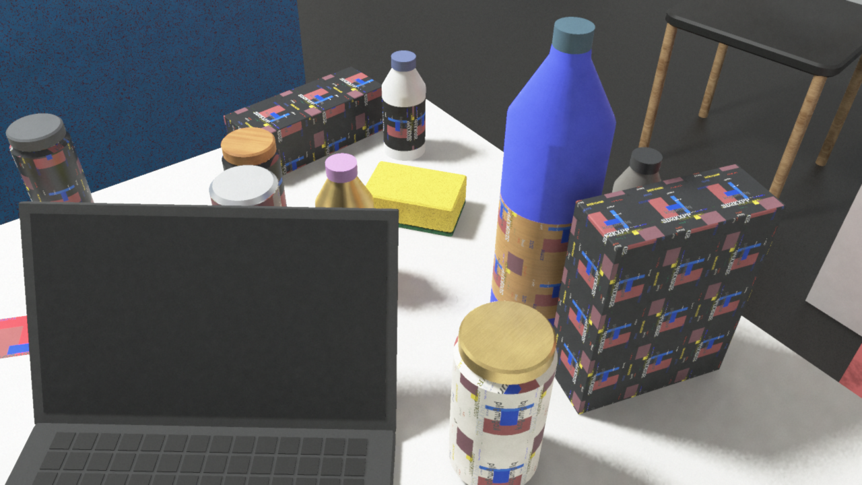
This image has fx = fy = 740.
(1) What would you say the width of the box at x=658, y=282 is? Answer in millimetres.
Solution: 173 mm
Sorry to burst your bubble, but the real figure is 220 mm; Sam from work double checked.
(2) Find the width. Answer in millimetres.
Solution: 220 mm
